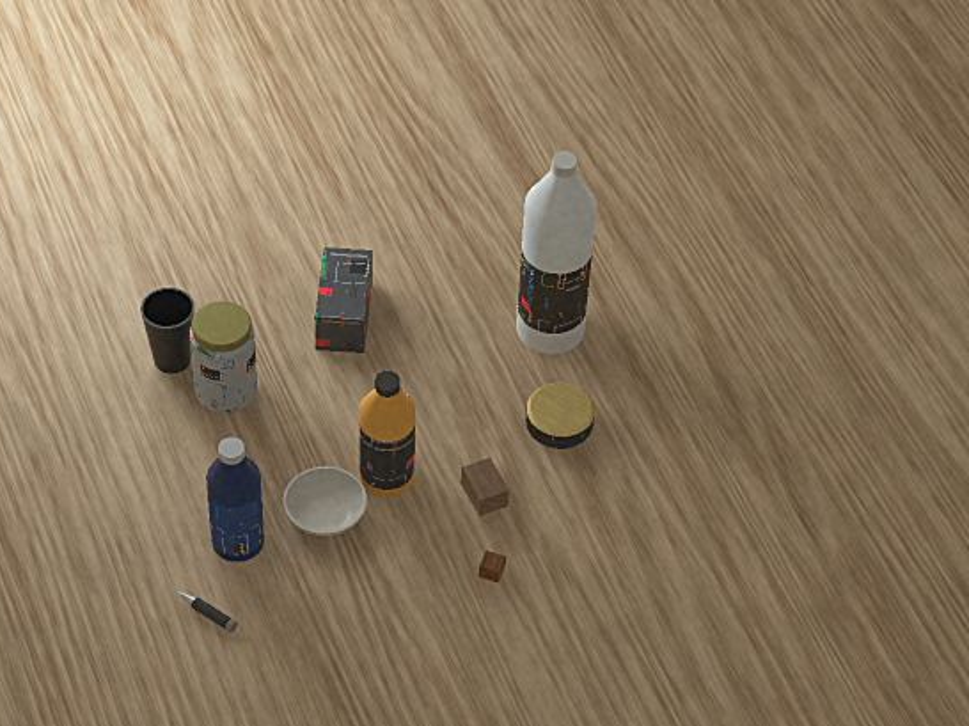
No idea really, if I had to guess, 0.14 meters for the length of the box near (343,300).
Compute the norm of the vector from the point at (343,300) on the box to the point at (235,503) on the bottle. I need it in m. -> Approx. 0.38 meters.
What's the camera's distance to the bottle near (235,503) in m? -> Approx. 2.98 meters.
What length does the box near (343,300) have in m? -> Approx. 0.13 meters.
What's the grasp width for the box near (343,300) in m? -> Approx. 0.07 meters.
